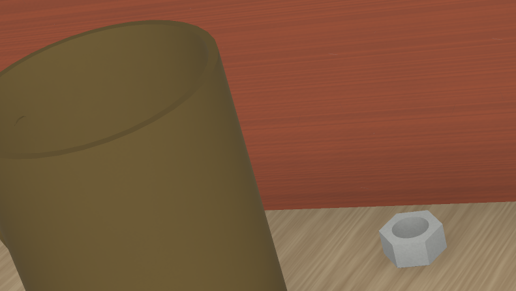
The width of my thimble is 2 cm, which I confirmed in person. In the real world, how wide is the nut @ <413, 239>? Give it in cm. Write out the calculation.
Distance from the camera ≈ 44.9 cm
Edge pixels: (381, 242), (444, 235)
Span in pixels = √((444 - 381)² + (242 - 235)²) = 63 px
Focal length ≈ 1290 px
Physical span = distance from the camera · span in pixels / focal length = 44.9 · 63 / 1290 = 2.2 cm
